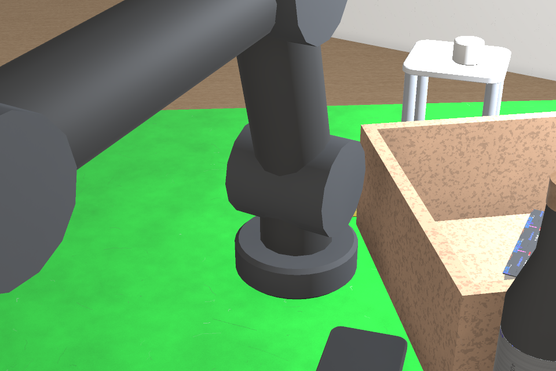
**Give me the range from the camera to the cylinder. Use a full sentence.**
The z-distance from the camera to the cylinder is 955 millimeters.

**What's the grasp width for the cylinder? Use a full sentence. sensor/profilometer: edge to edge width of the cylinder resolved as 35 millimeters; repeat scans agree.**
The width of the cylinder is 35 millimeters.

